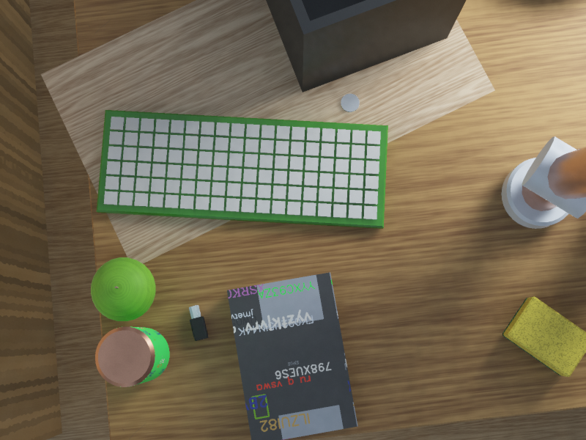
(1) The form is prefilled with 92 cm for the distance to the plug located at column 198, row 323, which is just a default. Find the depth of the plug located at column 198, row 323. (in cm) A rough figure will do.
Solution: The plug located at column 198, row 323 sits 109 cm from the camera.
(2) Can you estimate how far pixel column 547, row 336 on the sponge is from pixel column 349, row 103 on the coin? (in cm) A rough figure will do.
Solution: The distance from pixel column 349, row 103 on the coin to pixel column 547, row 336 on the sponge is 38 cm.
